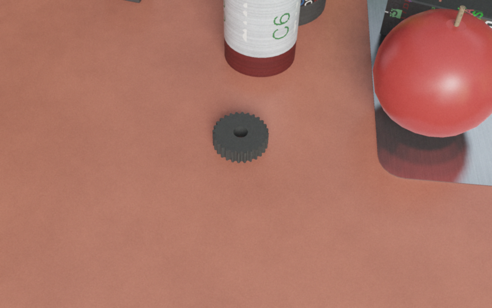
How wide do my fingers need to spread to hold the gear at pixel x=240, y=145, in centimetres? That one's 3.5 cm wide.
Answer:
3.5
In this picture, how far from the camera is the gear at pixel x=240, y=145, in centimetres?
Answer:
35
